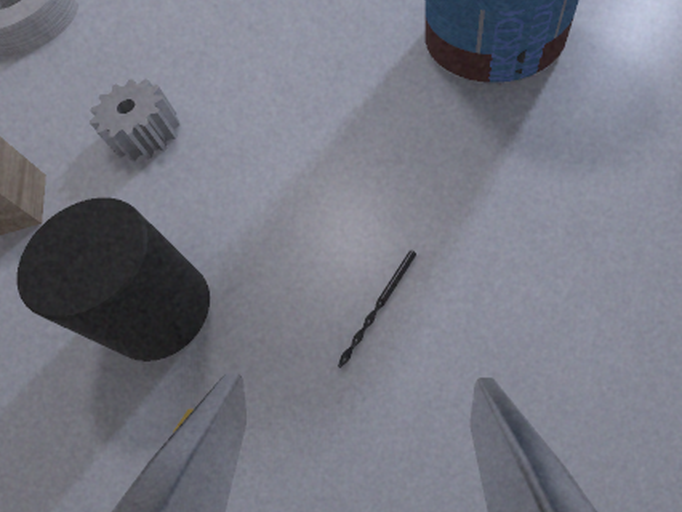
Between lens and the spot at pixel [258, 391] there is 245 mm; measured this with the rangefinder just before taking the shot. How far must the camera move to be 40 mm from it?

It works out to 205 mm.

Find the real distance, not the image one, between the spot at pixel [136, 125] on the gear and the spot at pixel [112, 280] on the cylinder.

Straight line: 144 mm.

